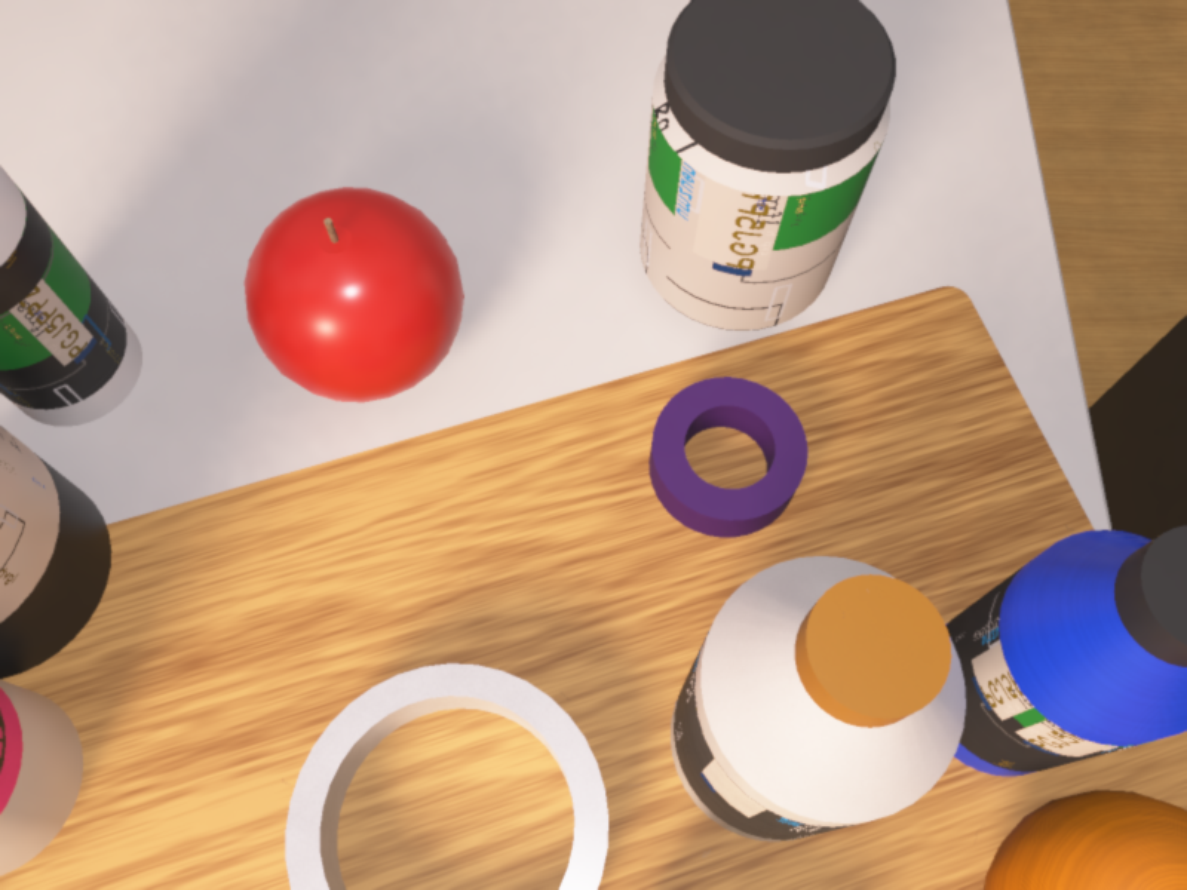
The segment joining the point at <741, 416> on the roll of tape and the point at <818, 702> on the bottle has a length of 17 centimeters.
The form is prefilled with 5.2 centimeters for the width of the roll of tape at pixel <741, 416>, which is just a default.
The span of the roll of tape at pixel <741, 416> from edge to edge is 5.4 centimeters.
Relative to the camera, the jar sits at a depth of 30.9 centimeters.
